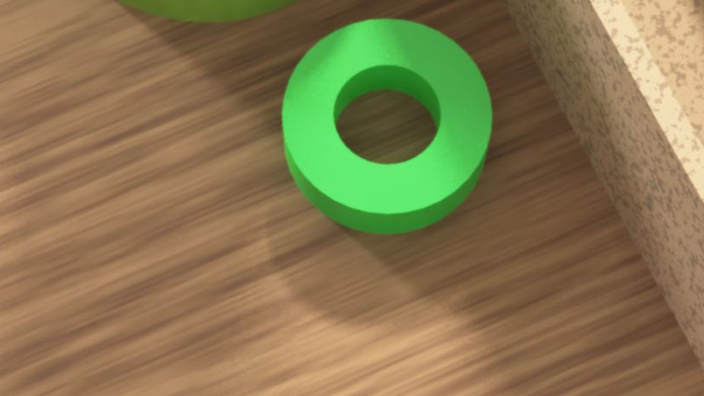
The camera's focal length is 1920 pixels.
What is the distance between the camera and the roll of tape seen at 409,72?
Somewhere near 57.4 cm.
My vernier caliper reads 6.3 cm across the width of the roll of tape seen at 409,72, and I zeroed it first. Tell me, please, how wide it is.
Based on your figure, 6.3 cm.
